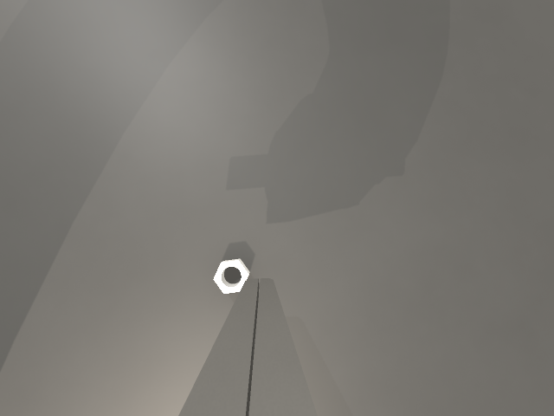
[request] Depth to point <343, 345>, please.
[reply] Roughly 14.8 cm
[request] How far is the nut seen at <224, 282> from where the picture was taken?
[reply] Roughly 14.2 cm
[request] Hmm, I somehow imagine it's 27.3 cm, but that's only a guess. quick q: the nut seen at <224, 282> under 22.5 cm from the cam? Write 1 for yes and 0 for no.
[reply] 1
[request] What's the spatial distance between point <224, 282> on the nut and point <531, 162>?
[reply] Roughly 25 cm
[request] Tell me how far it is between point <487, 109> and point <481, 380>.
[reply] Roughly 19.9 cm
